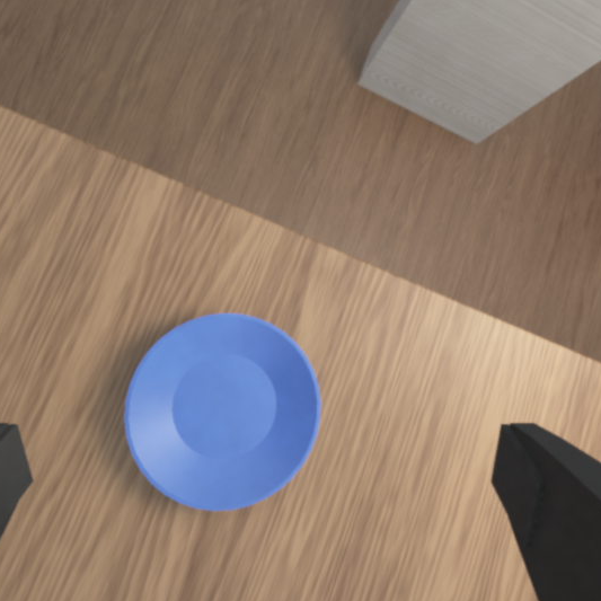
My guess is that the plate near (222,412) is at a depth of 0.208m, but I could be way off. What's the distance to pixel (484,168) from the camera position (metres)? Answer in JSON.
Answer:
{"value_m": 1.514}
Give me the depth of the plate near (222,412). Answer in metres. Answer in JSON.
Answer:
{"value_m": 0.383}
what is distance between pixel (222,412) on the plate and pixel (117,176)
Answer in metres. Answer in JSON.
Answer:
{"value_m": 0.214}
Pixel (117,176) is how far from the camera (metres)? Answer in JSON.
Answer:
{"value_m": 0.381}
